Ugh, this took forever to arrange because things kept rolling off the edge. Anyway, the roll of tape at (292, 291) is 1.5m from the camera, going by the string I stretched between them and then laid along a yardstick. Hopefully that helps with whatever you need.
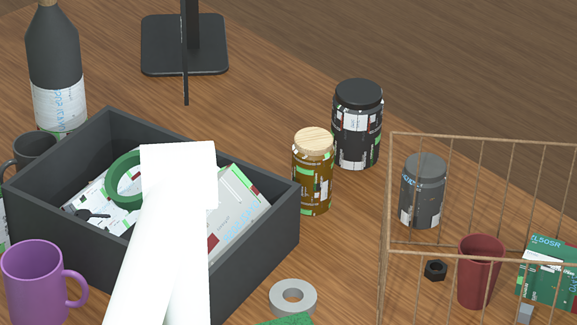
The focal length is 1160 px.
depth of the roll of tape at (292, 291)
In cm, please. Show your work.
Depth = 150.0 cm (given)
There's nothing to calculate: the depth is 150.0 cm.
